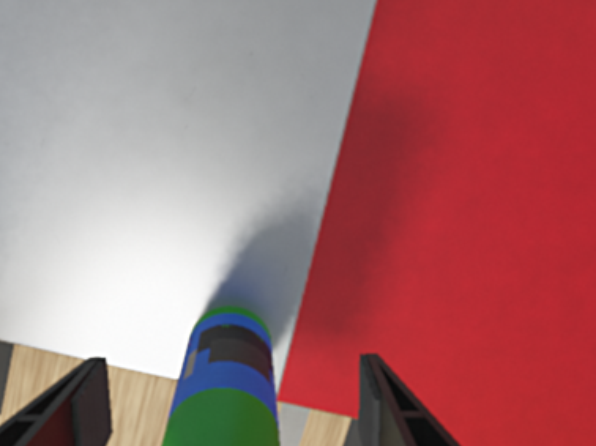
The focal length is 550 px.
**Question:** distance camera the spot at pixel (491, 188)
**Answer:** 1125 mm

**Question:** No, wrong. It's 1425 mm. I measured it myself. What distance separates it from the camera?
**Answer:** 1425 mm

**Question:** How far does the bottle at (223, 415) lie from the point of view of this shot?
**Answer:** 381 mm

